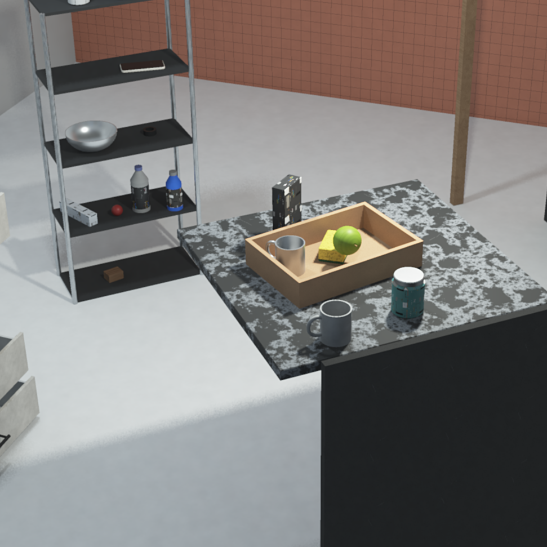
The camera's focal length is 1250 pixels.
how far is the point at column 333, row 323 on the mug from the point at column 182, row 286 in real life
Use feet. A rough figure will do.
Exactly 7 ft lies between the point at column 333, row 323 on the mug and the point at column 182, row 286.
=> 7 ft
